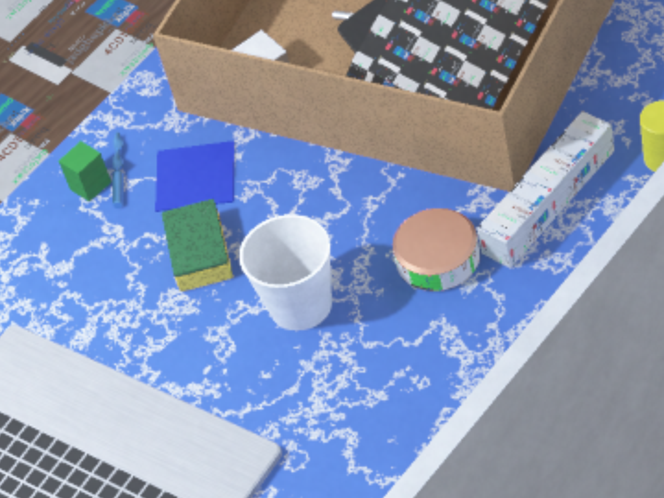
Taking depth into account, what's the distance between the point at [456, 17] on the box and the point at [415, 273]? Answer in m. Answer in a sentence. The point at [456, 17] on the box and the point at [415, 273] are 0.3 m apart.
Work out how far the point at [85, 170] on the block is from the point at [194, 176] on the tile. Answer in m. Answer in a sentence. Measured point to point, the point at [85, 170] on the block and the point at [194, 176] on the tile are 0.12 m apart.
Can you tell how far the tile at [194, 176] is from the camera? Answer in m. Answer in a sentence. The camera sees the tile at [194, 176] at a depth of 2.46 m.
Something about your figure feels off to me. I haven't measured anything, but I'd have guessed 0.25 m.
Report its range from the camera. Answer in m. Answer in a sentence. The tile at [194, 176] has a depth from the camera of 2.46 m.
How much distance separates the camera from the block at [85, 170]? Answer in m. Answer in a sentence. The block at [85, 170] is at a depth of 2.44 m.
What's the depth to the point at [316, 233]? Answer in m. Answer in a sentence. Along the camera's viewing axis, the point at [316, 233] is 2.28 m out.
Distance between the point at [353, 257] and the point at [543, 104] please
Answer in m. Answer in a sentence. The 3D distance between the point at [353, 257] and the point at [543, 104] comes to 0.25 m.
